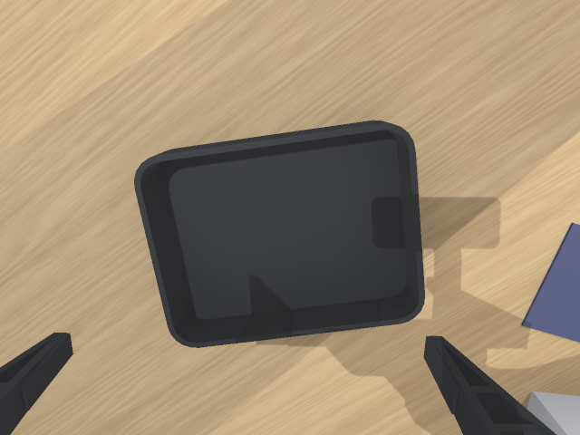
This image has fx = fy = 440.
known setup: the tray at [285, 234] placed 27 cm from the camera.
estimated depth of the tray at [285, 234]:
27 cm
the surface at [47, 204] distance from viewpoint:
27 cm
